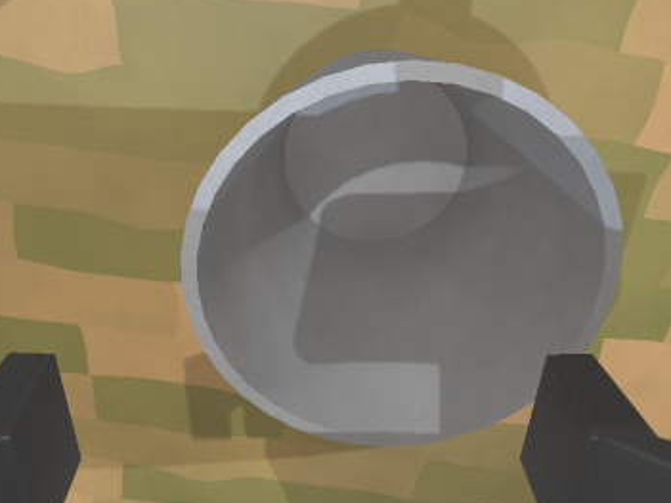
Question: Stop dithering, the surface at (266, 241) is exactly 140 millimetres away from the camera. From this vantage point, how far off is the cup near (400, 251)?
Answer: 164 millimetres

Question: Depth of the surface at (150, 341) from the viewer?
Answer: 187 millimetres

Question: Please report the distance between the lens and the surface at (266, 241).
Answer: 140 millimetres

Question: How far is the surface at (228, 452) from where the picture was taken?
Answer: 208 millimetres

